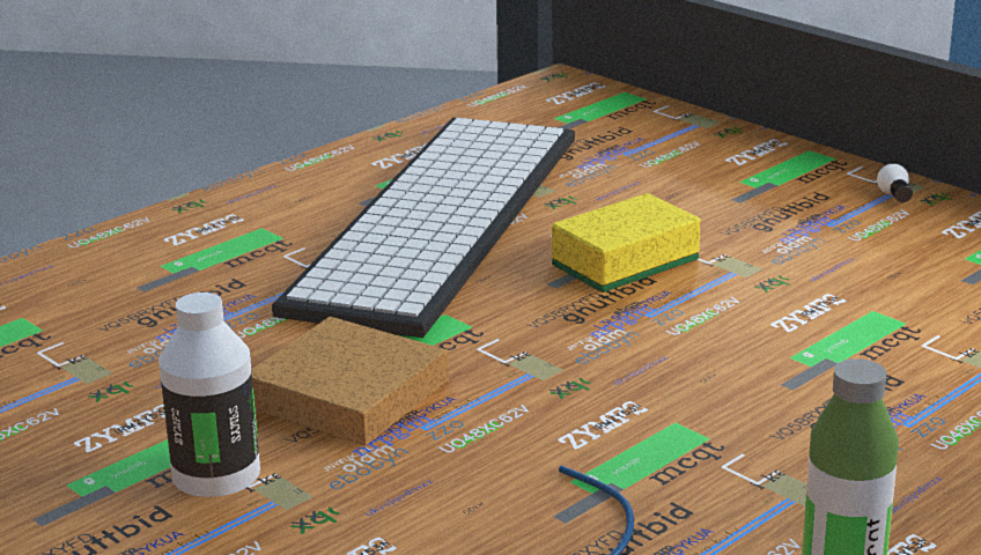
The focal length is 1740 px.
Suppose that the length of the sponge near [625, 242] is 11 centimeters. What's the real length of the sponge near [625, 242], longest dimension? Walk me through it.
Actual size = 11.0 cm (your figure)
No estimate is needed, so the answer is 11.0 cm.
